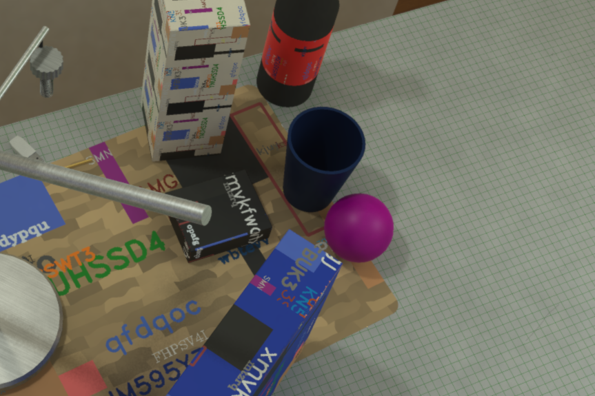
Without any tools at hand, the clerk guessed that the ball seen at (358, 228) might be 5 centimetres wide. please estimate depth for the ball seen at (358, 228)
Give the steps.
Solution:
Actual size ≈ 6.5 cm
Opposite edges: (324, 227), (393, 227)
Size in the image = 393 - 324 = 69 px
Focal length ≈ 1220 px
Distance from the camera = focal length · actual size / size in the image = 1220 · 6.5 / 69 = 114.9 cm
